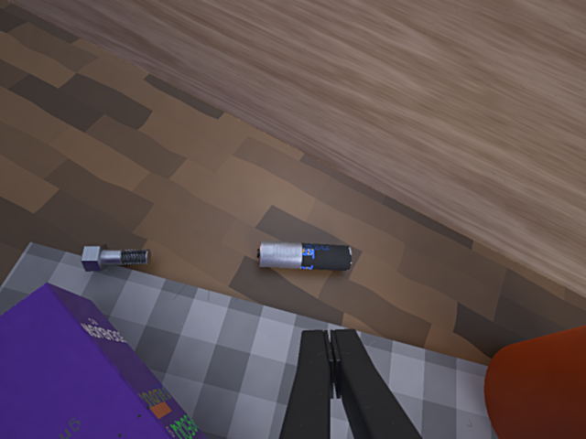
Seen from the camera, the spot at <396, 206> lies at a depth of 21 centimeters.
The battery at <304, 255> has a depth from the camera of 17 centimeters.
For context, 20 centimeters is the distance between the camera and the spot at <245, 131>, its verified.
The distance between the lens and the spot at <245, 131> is 20 centimeters.
